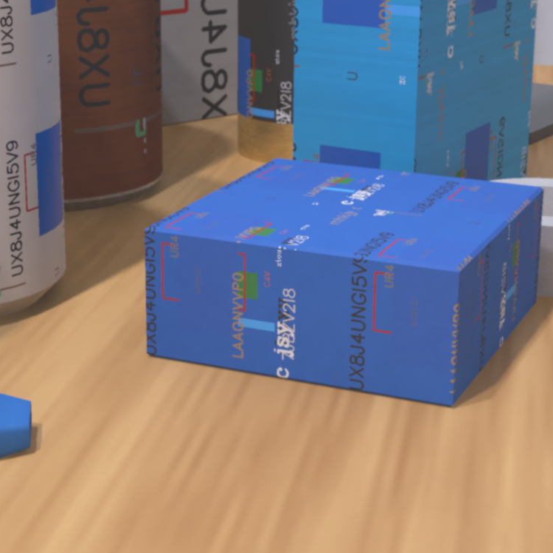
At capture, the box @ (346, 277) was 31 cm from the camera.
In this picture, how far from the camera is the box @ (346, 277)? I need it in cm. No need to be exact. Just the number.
31
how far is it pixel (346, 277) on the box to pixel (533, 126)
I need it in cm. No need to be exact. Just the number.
26
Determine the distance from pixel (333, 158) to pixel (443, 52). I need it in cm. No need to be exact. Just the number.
4
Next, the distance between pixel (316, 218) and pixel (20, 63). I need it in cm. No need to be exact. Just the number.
8
